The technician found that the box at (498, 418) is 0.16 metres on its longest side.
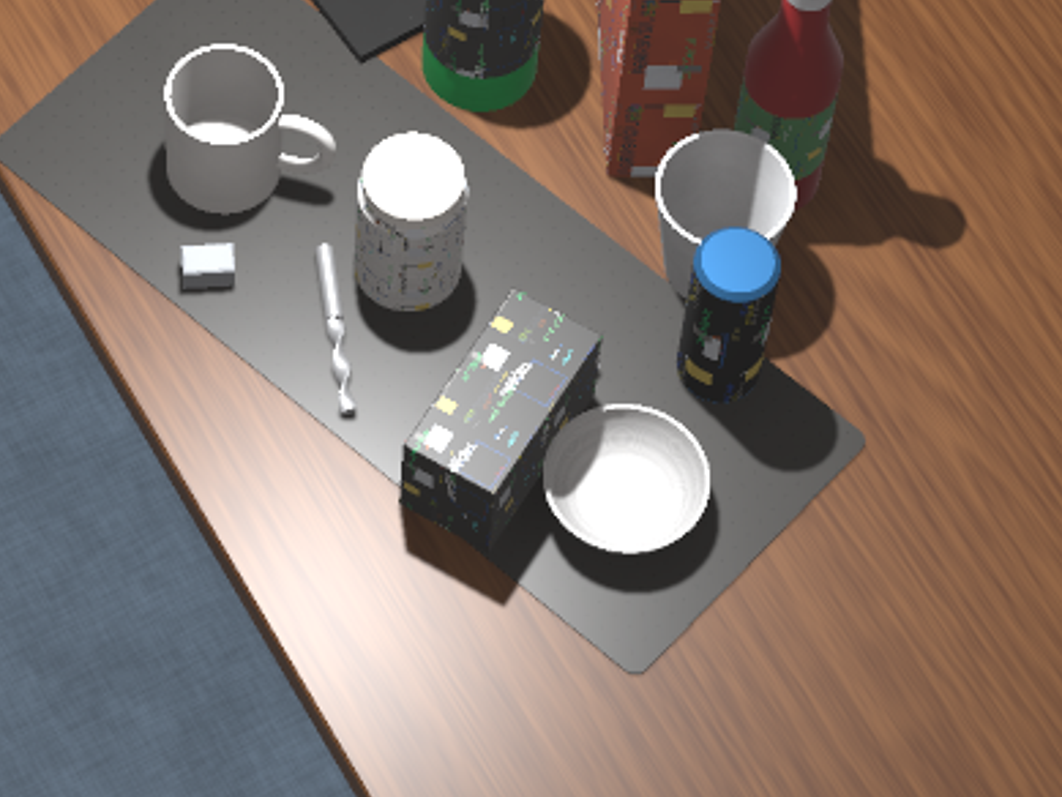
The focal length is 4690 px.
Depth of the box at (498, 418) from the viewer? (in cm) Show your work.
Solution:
True size = 16.0 cm (from the question)
Edge pixels: (431, 521), (568, 317)
Size in pixels = sqrt((568 - 431)^2 + (521 - 317)^2) = 246 px
Depth = focal length * true size / size in pixels = 4690 * 16.0 / 246 = 305.0 cm
